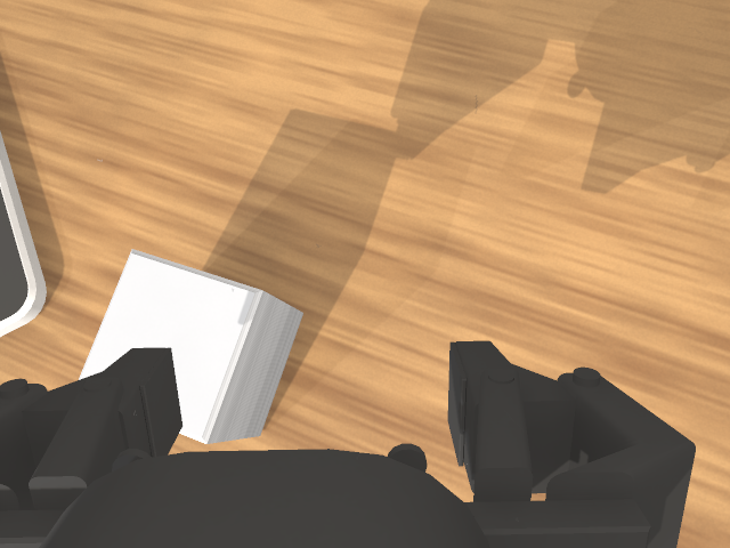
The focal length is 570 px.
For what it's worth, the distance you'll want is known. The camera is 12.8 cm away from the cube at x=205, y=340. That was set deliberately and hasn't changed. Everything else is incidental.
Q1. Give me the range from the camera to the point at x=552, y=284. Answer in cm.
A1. ~15.2 cm

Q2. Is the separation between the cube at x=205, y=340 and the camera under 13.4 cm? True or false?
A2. true

